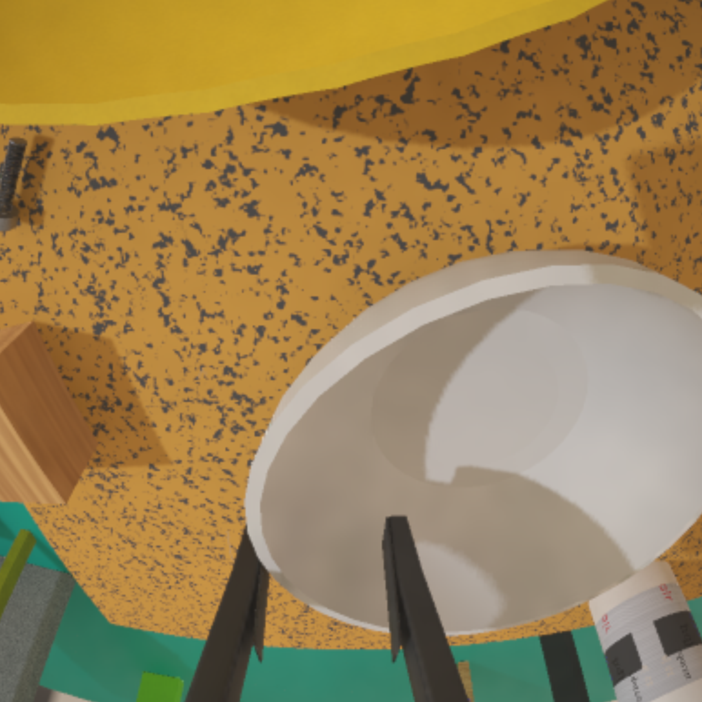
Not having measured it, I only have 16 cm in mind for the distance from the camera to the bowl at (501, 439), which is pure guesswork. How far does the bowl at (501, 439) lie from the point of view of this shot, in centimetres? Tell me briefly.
Approximately 12.8 cm.
